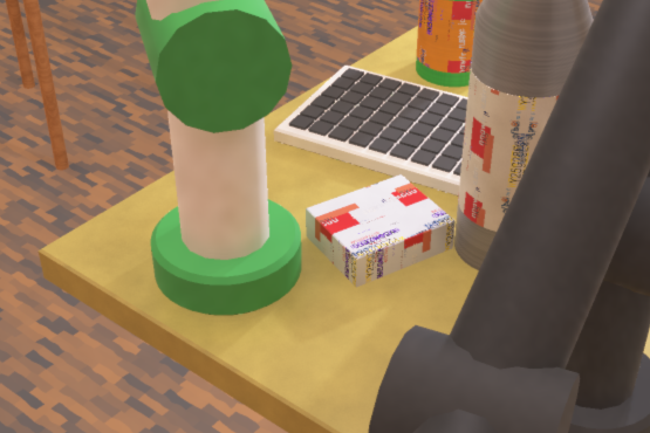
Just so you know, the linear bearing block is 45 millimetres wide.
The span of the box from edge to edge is 92 millimetres.
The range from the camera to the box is 753 millimetres.
